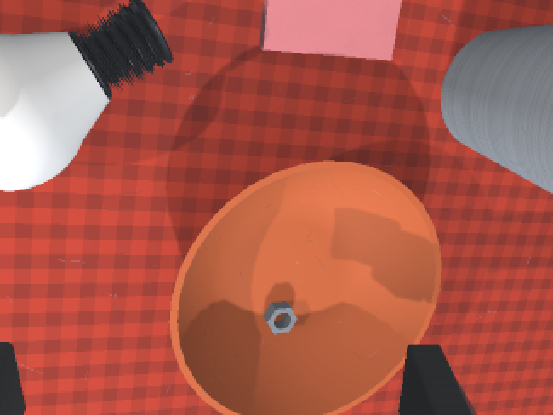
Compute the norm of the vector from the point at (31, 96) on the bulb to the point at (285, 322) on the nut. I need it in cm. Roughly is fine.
16 centimeters
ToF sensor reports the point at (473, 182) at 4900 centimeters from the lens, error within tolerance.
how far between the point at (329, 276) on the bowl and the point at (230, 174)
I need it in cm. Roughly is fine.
7 centimeters
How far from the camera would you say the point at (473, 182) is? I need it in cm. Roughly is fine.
About 30 centimeters, going by the photo. Is 4900 centimeters a typo?
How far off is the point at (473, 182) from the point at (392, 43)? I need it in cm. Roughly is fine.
9 centimeters
